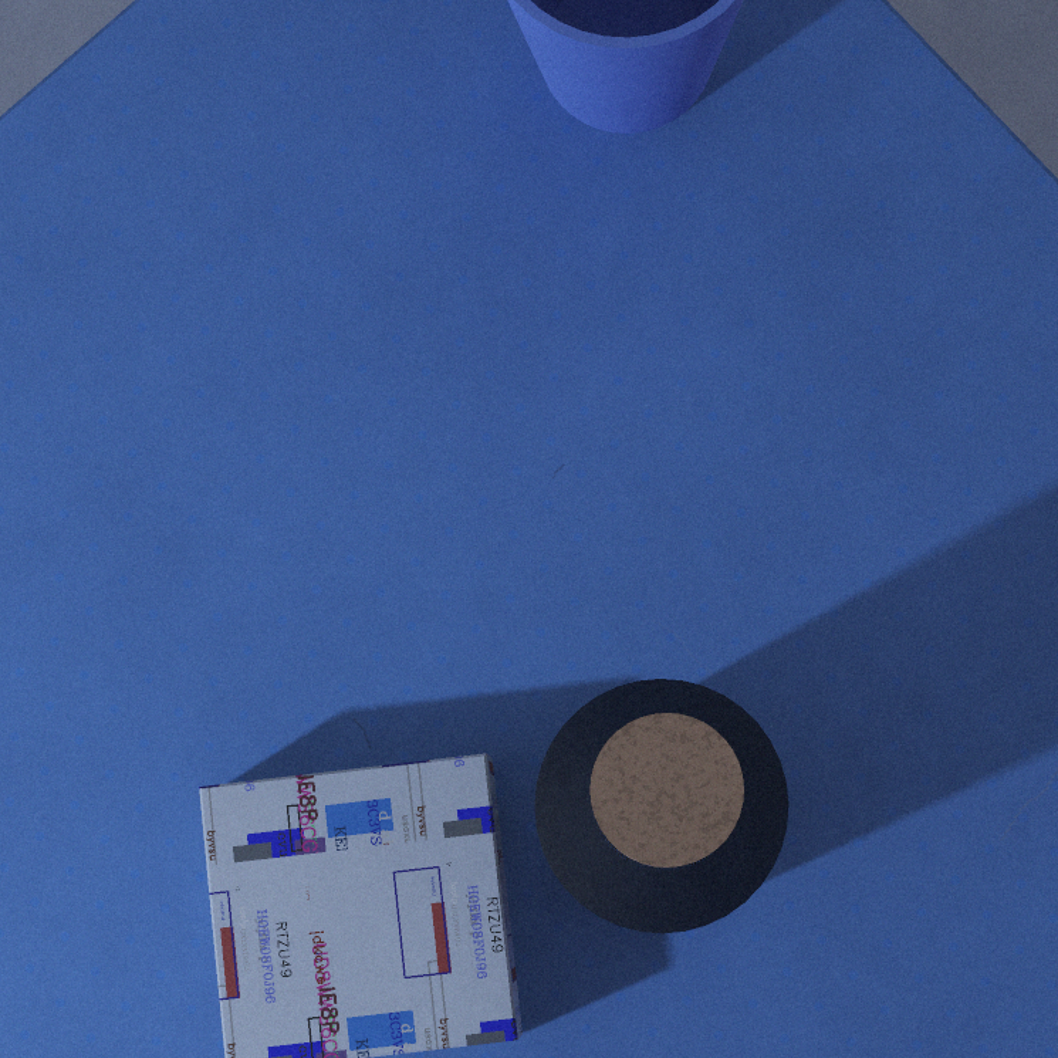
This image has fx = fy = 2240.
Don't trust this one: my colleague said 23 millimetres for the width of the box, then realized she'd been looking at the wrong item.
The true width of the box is 84 millimetres.
